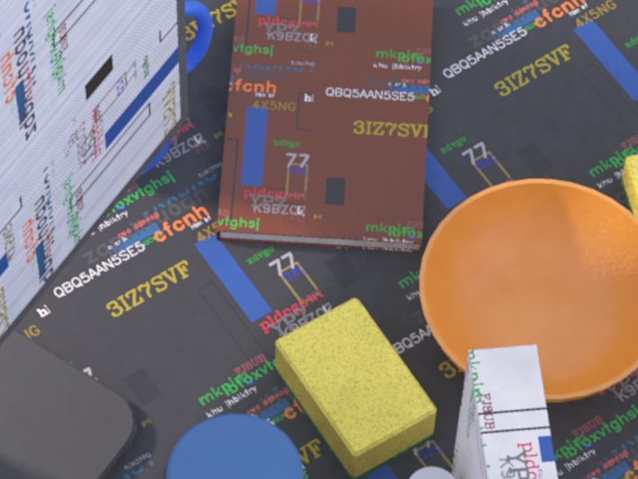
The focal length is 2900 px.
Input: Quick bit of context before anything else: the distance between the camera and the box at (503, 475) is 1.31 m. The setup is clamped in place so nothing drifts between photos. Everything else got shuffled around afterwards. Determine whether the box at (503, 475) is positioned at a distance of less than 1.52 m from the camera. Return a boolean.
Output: True
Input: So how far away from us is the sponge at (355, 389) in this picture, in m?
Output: Approx. 1.45 m.
